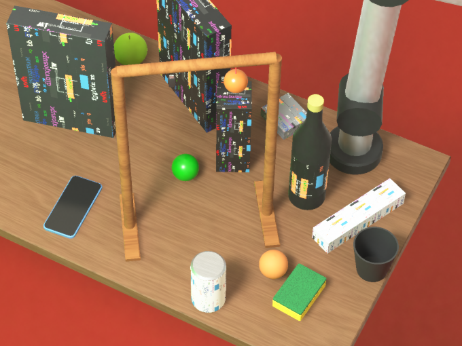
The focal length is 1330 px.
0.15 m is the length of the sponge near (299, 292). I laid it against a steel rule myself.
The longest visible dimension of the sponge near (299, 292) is 0.15 m.
